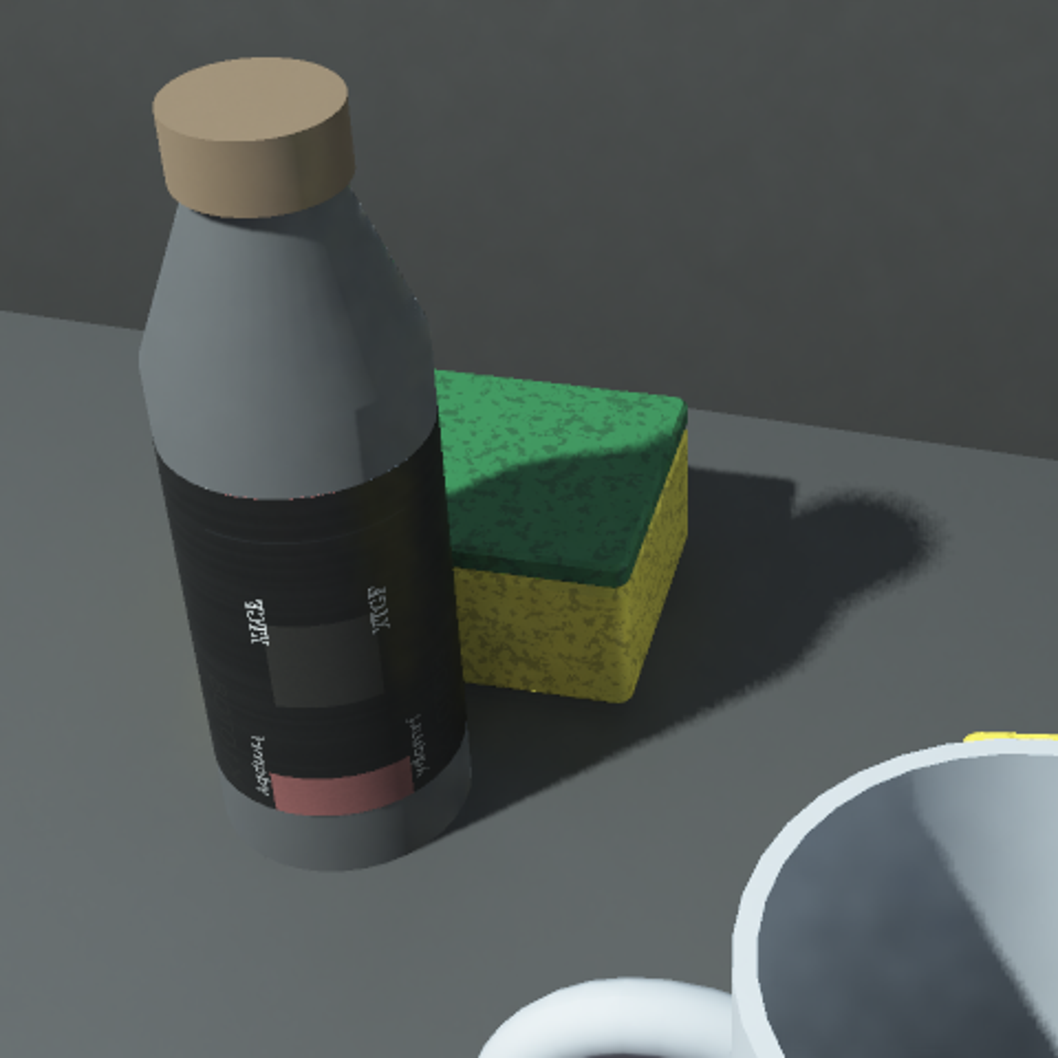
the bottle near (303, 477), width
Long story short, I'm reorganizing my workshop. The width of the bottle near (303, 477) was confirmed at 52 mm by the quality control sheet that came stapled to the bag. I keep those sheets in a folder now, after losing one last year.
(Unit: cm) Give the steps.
Real span ≈ 5.2 cm (given)
There's nothing to calculate: the width is 5.2 cm.
